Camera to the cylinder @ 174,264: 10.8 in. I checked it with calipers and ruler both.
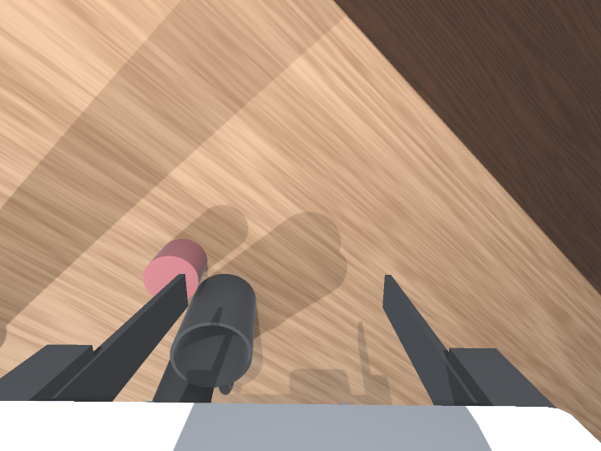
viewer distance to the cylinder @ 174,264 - 10.8 in
